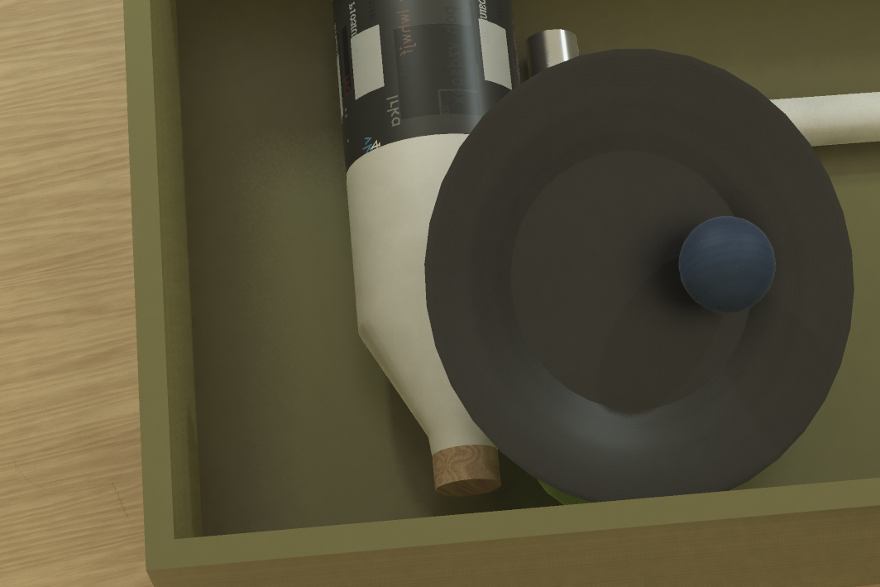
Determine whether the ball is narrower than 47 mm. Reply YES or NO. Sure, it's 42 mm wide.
YES
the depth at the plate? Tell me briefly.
922 mm.
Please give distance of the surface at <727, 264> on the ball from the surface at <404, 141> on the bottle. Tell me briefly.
165 mm
